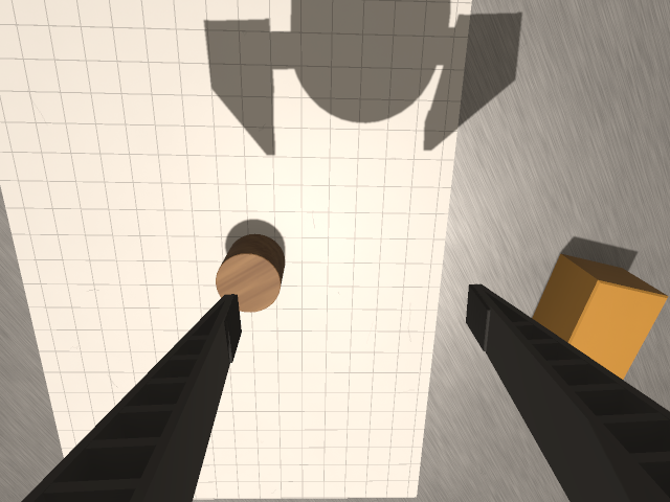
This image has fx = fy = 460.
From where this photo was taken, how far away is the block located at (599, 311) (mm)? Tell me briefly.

Roughly 270 mm.

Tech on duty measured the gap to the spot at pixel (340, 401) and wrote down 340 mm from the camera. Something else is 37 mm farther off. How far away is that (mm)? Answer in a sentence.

It works out to 377 mm.

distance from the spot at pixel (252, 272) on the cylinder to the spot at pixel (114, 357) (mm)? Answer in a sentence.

I get 138 mm.

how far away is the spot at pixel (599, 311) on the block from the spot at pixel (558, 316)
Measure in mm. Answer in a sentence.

It comes to 27 mm.

